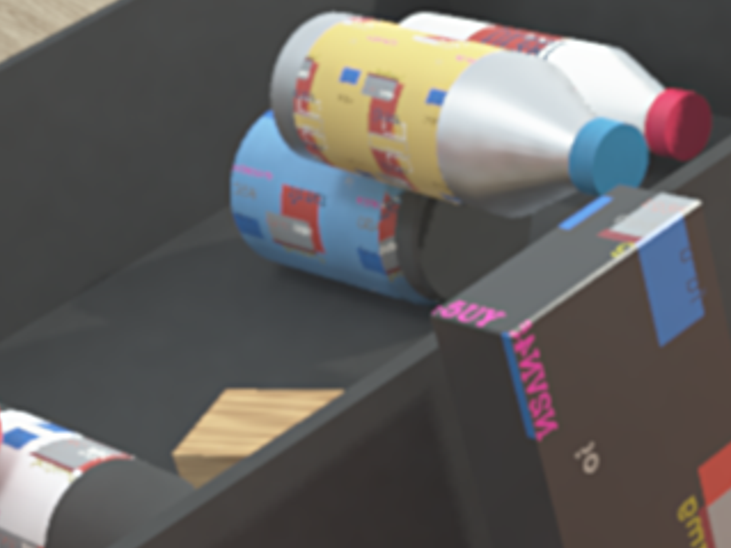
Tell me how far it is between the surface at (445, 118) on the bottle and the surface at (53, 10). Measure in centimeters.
321.1
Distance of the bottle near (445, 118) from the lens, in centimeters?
108.4
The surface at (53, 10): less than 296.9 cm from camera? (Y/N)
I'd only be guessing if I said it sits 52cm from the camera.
N
